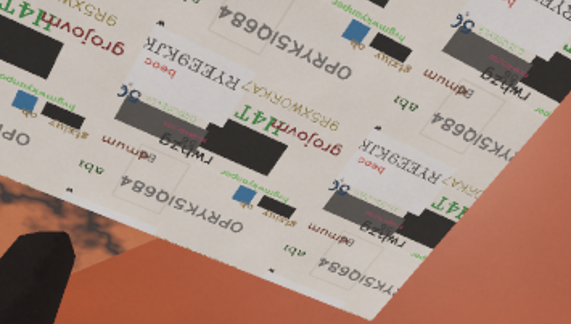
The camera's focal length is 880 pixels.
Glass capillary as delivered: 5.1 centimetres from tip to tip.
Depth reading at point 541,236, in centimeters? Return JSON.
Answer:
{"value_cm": 29.1}
